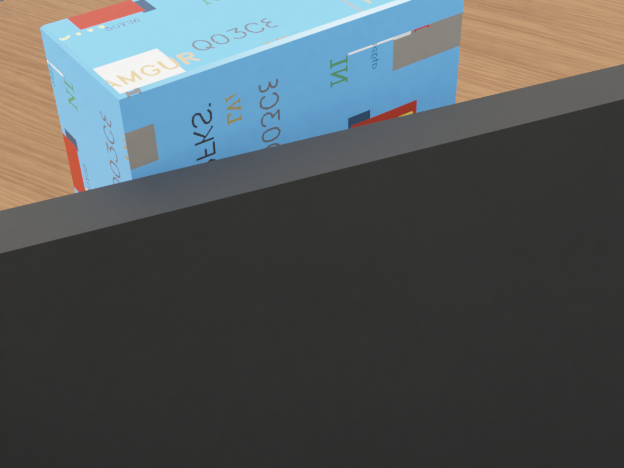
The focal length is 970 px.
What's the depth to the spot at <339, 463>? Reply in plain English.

Seen from the camera, the spot at <339, 463> lies at a depth of 0.258 meters.

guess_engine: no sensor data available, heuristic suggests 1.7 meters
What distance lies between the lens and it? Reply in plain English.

Along the camera's viewing axis, the spot at <339, 463> is 0.258 meters out.

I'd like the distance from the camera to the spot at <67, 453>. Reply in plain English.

Seen from the camera, the spot at <67, 453> lies at a depth of 0.217 meters.

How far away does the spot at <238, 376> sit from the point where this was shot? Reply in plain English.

Relative to the camera, the spot at <238, 376> sits at a depth of 0.224 meters.

